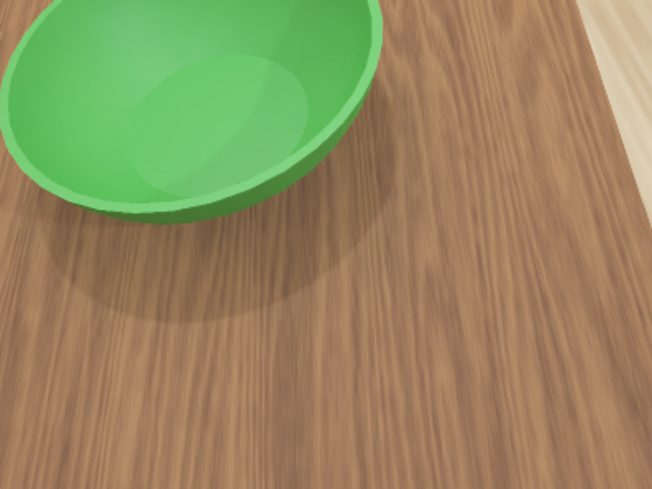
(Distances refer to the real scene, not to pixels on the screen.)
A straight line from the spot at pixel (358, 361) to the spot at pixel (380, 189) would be 57 mm long.
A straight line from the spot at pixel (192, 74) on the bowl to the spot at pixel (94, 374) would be 113 mm long.
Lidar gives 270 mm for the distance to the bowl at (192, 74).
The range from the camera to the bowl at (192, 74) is 270 mm.
